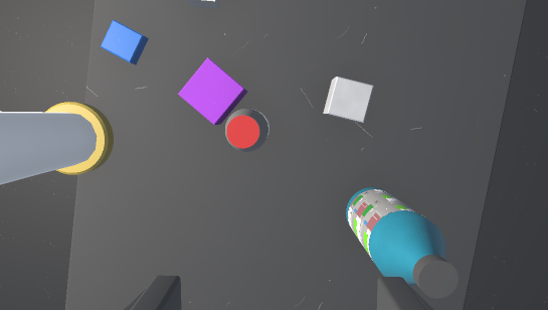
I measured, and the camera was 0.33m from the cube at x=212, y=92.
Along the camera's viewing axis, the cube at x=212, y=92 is 0.33m out.
